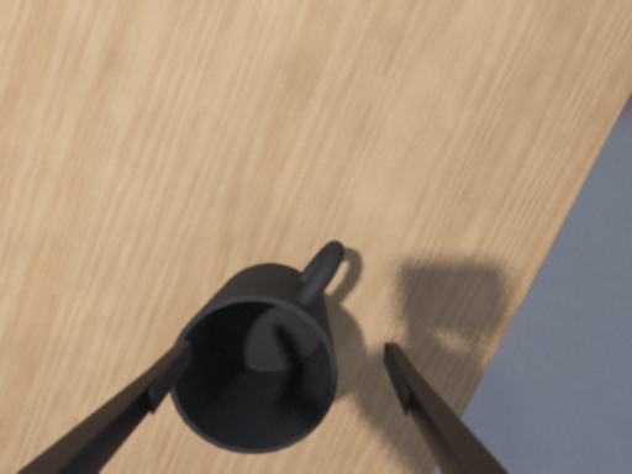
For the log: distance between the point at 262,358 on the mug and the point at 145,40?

23.5 centimeters

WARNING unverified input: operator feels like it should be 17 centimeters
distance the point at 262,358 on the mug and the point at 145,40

23.5 centimeters

